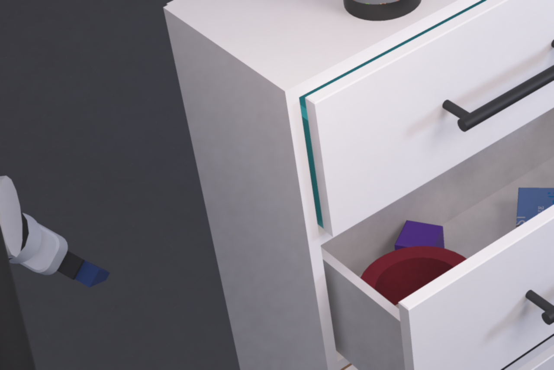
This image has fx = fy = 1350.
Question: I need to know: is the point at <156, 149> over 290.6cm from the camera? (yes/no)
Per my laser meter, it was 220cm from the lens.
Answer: no

